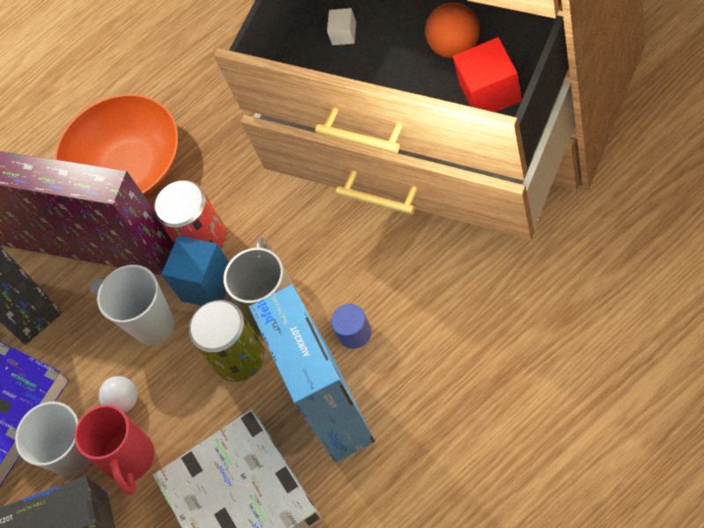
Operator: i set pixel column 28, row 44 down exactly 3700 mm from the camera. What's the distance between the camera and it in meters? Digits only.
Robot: 3.7
